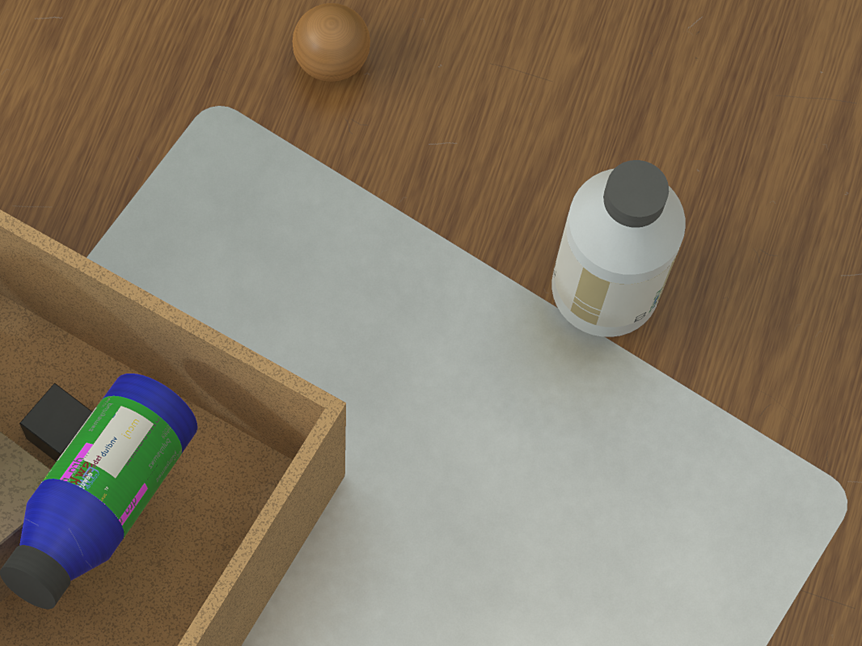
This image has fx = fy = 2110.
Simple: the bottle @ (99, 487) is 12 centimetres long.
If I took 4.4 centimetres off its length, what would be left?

That would be 7.6 centimetres.

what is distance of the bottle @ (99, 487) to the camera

97.2 centimetres.

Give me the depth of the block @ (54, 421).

The camera is 107.3 centimetres from the block @ (54, 421).

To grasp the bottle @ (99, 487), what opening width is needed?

4.6 centimetres wide.

